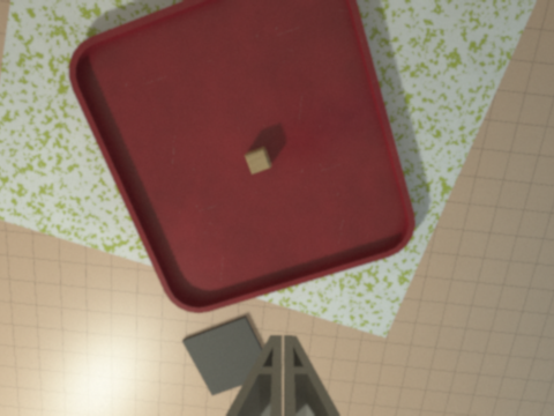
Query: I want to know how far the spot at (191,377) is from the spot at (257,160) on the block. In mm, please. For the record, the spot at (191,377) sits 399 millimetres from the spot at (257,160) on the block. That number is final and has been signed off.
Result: I get 399 millimetres.
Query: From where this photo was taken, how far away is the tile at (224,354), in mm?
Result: 695 millimetres from the camera.
